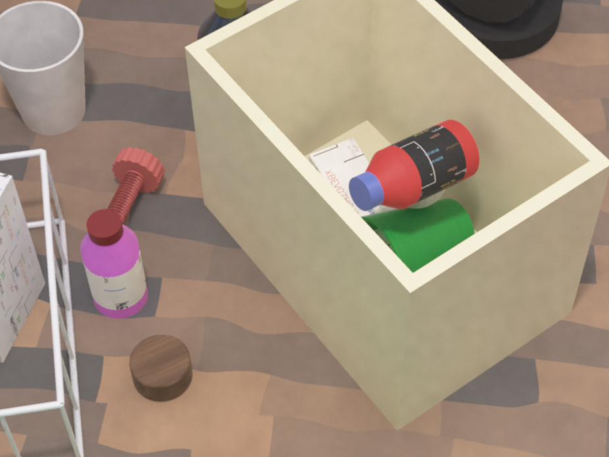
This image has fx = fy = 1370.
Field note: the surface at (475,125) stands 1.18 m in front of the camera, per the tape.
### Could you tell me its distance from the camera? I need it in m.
1.18 m

